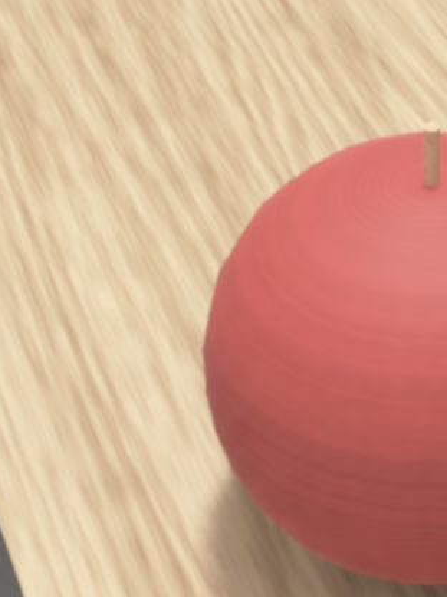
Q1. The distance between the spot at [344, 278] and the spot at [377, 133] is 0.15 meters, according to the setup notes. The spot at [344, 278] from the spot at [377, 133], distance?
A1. 0.15 meters

